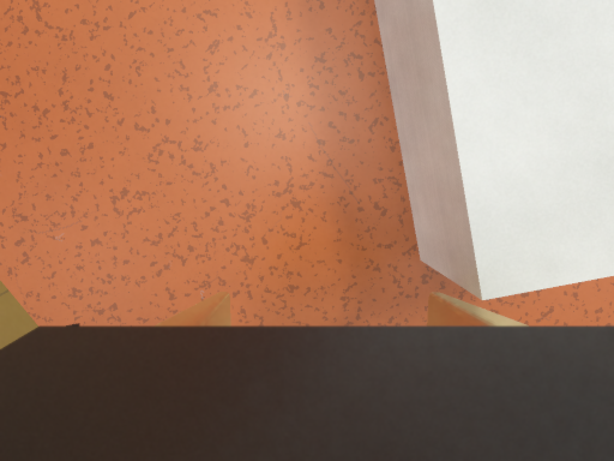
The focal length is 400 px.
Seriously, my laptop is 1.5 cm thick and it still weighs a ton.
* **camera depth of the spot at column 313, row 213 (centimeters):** 18.9
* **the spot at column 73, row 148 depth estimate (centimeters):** 18.9
